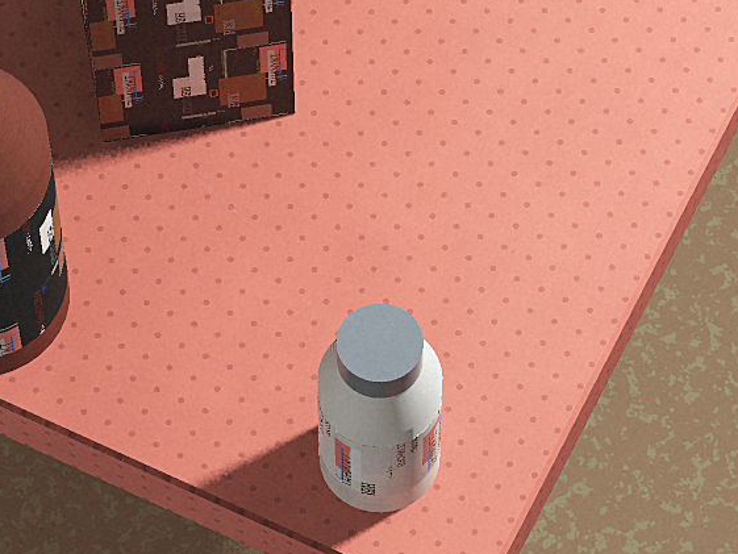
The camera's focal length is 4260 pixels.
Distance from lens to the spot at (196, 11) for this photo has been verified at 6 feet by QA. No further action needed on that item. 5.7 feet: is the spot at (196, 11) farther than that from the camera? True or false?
true
